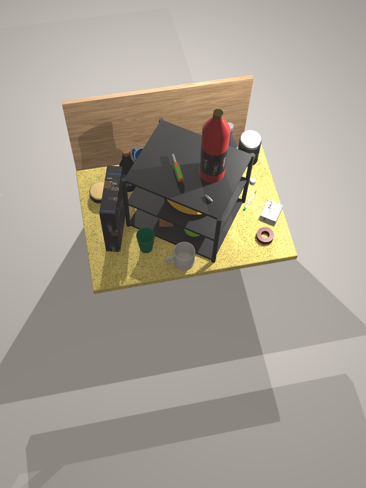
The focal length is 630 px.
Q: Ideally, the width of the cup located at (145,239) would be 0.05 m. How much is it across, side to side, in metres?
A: 0.06 m
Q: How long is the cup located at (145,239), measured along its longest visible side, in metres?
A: 0.1 m
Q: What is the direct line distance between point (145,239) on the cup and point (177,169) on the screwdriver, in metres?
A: 0.34 m
